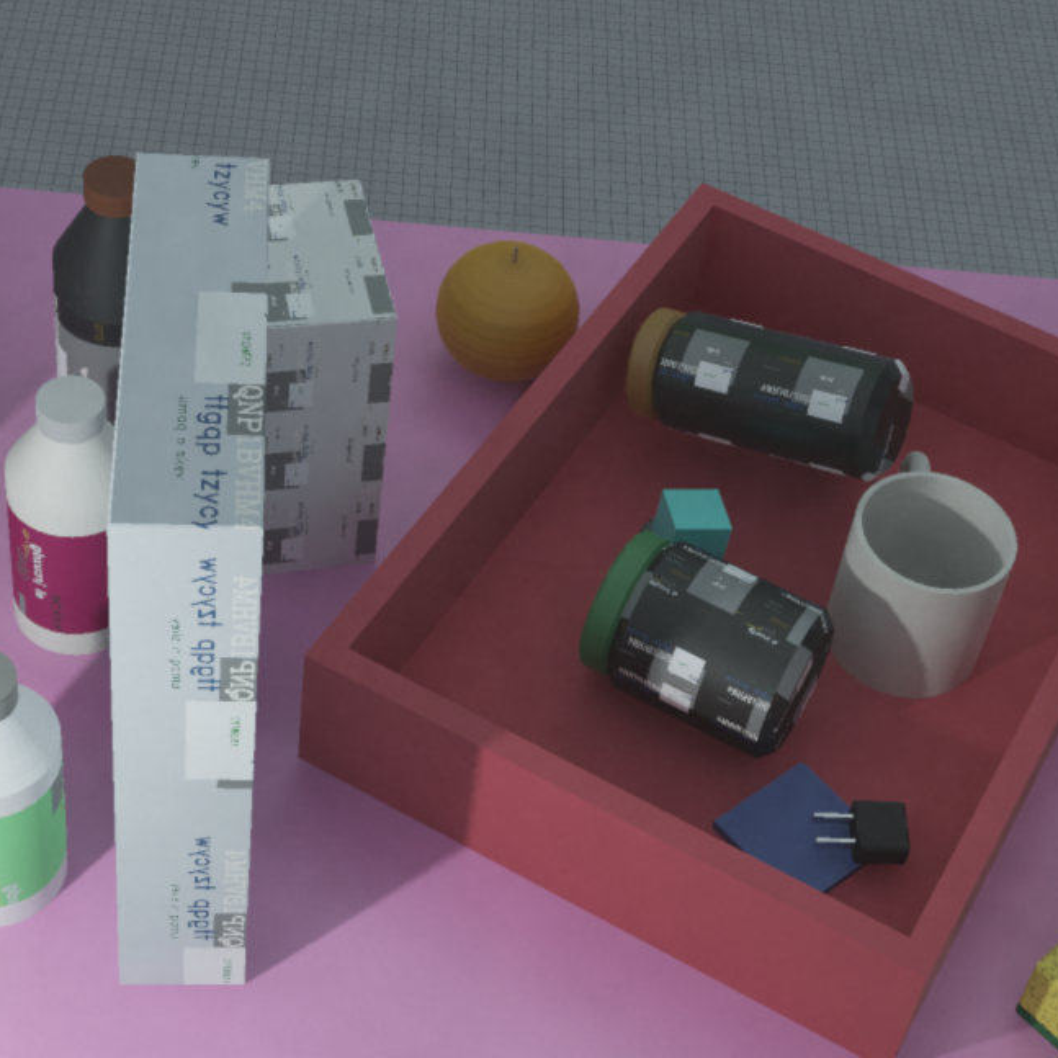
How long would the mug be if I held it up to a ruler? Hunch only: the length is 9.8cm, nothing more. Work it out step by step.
Depth ≈ 116.5 cm
Endpoints: (877, 688), (956, 480)
Size in pixels = √((956 − 877)² + (688 − 480)²) = 222 px
Focal length ≈ 2390 px
Real size = depth × size in pixels / focal length = 116.5 × 222 / 2390 = 10.8 cm
